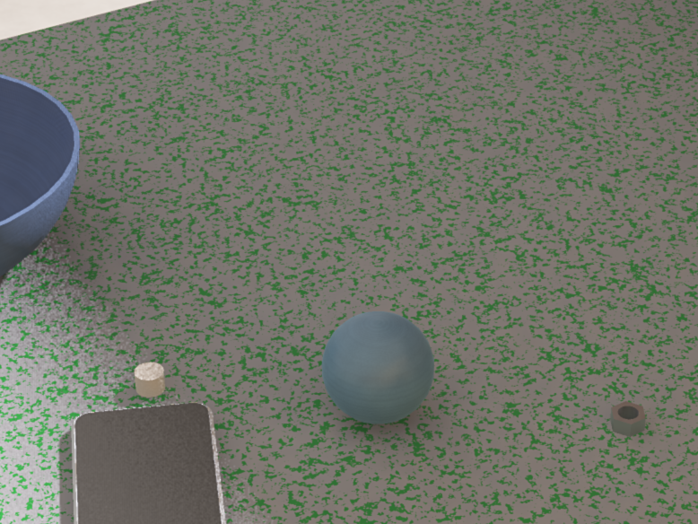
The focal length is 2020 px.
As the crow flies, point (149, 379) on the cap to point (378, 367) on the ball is 12.8 centimetres.
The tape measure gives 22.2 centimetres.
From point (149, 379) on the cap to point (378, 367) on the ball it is 22.2 centimetres.
